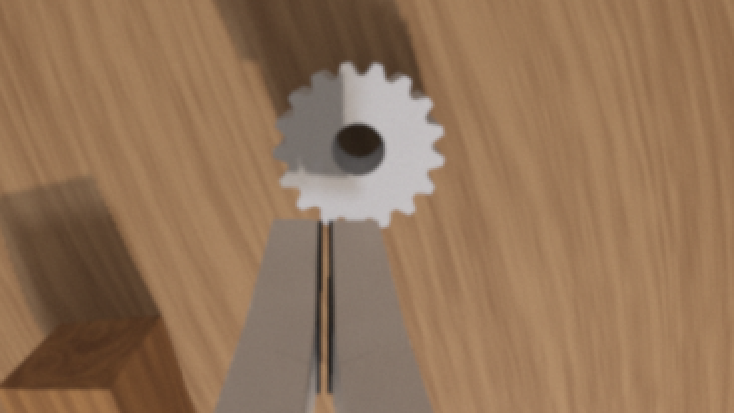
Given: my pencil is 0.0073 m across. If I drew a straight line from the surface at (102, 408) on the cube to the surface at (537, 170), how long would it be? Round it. 0.14 m
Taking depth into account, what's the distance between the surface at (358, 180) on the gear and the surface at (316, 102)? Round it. 0.02 m
